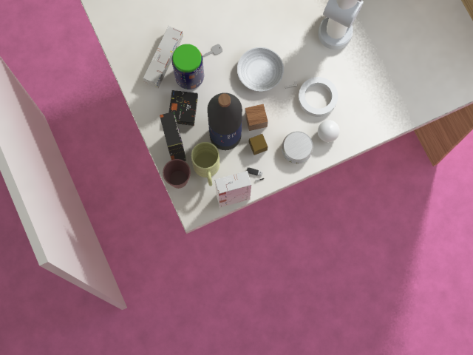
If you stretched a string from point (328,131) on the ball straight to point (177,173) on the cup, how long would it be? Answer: approx. 1.4 ft
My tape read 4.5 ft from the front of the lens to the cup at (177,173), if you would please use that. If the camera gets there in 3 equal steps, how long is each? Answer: 1.5 ft
